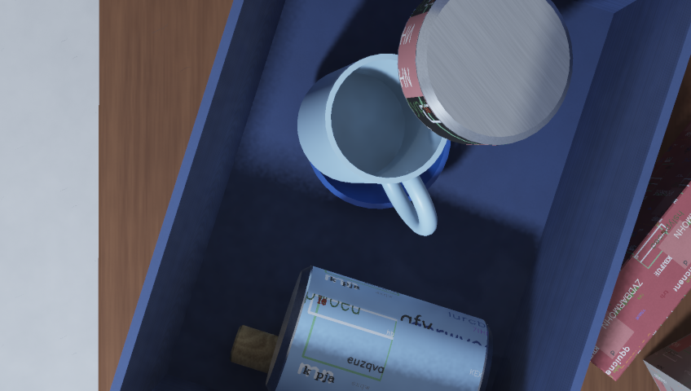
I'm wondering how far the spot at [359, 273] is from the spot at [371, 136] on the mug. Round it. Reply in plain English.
9 centimeters or so.
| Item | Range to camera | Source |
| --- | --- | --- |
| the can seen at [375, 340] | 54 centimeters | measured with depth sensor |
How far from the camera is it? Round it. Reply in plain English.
54 centimeters, going by the figure you gave.
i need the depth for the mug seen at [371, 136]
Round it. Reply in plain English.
That's 61 centimeters.
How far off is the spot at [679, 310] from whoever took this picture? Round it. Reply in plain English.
The depth is 63 centimeters.
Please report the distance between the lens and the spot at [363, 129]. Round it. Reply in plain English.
61 centimeters.
